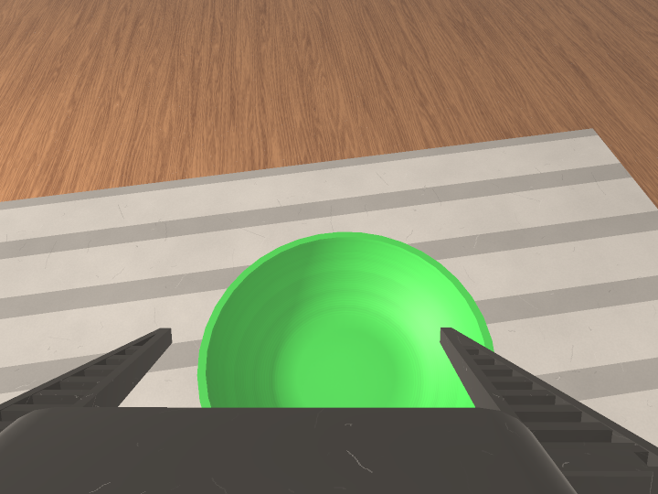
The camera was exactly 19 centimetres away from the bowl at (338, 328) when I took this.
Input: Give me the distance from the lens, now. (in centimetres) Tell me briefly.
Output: The bowl at (338, 328) is at a depth of 19 centimetres.
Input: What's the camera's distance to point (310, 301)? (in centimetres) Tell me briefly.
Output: The range from the camera to point (310, 301) is 19 centimetres.
